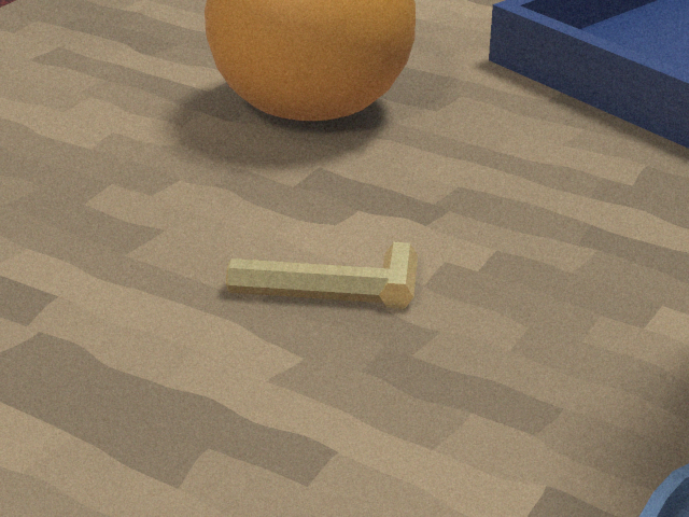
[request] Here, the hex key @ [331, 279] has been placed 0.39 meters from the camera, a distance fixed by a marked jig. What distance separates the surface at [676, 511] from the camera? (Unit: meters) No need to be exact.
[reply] 0.31 meters
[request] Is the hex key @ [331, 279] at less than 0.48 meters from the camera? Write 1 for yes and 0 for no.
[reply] 1
